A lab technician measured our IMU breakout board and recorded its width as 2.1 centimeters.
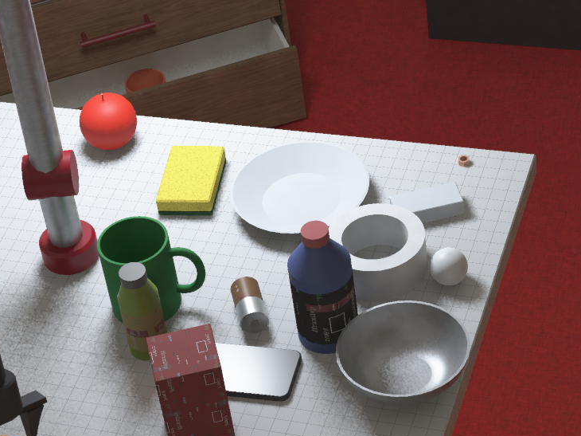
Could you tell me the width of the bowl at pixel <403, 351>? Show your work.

Depth ≈ 209.2 cm
Edge pixels: (336, 353), (469, 353)
Span in the image = 469 − 336 = 133 px
Focal length ≈ 1940 px
Physical span = depth × span in the image / focal length = 209.2 × 133 / 1940 = 14.3 cm
